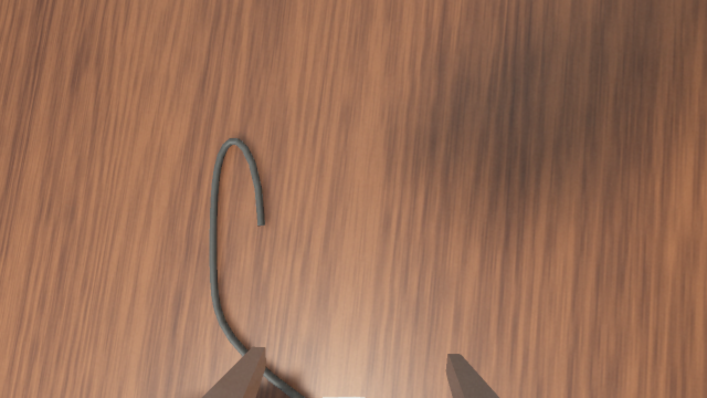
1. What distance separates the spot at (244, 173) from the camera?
Estimated at 240 mm.
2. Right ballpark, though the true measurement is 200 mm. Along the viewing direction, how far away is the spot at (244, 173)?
The answer is 200 mm.
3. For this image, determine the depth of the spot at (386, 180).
184 mm from the camera.
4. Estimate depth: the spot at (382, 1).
The depth is 194 mm.
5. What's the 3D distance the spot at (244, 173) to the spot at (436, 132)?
It comes to 102 mm.
